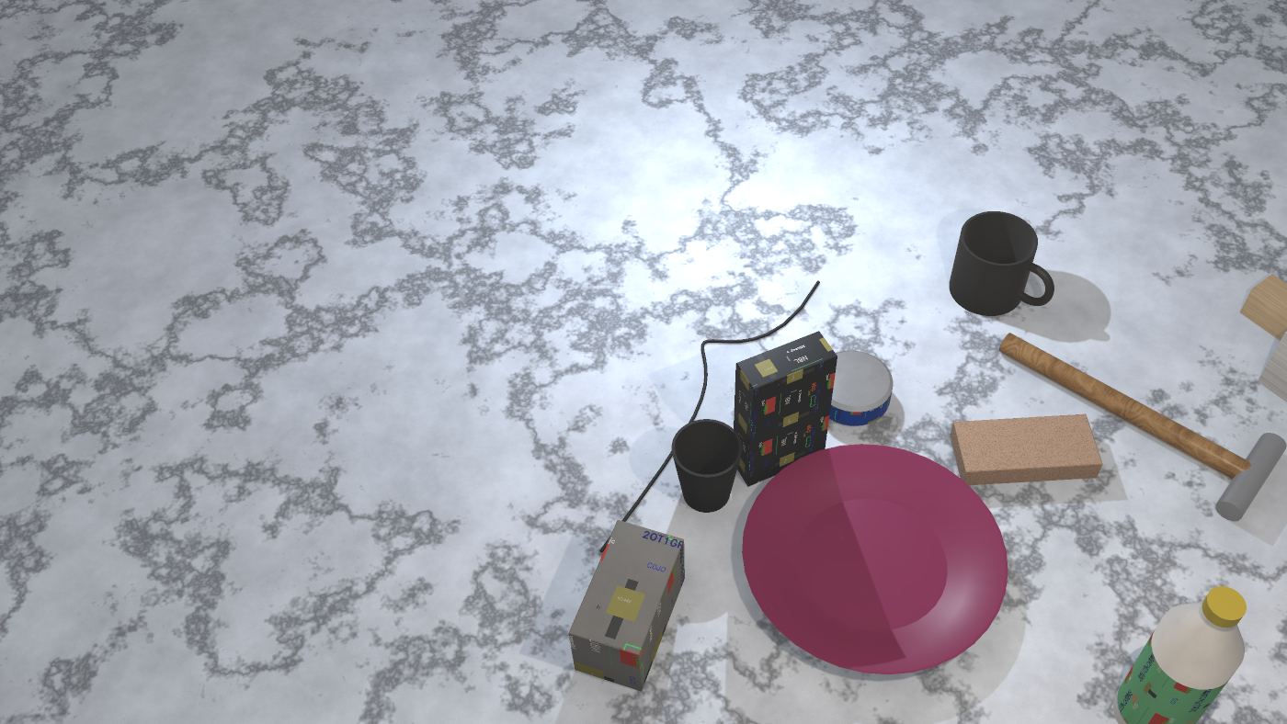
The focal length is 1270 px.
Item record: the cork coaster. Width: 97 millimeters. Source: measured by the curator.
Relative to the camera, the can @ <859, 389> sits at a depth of 1377 millimeters.
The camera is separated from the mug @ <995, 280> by 1434 millimeters.
